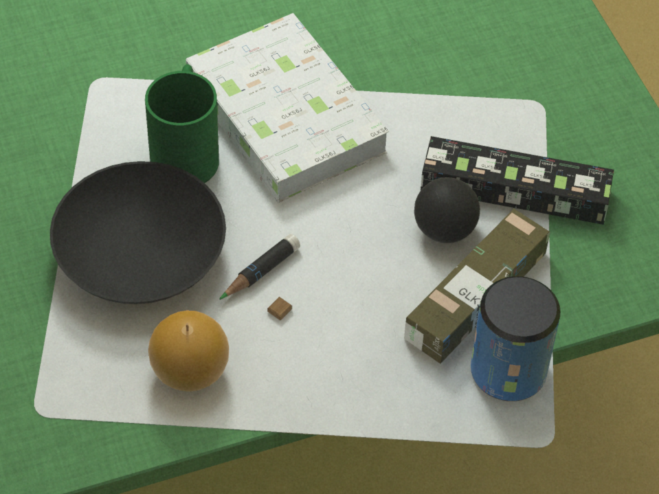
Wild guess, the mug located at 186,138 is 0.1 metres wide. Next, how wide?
Close to 0.07 metres.
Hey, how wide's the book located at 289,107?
Probably around 0.14 metres.
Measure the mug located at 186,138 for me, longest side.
0.1 metres, roughly.
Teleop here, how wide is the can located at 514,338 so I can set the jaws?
It's about 0.07 metres across.
